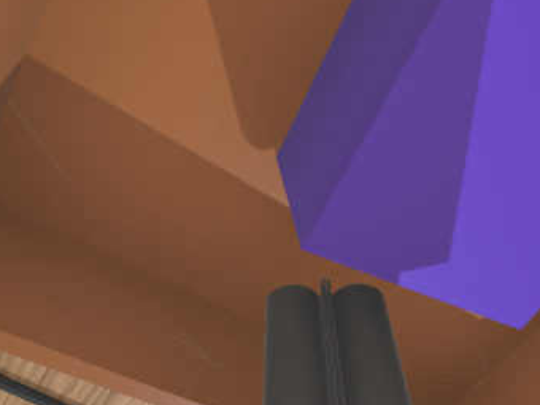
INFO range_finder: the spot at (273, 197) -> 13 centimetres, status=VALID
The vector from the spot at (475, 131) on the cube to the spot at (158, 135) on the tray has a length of 9 centimetres.
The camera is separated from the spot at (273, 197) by 13 centimetres.
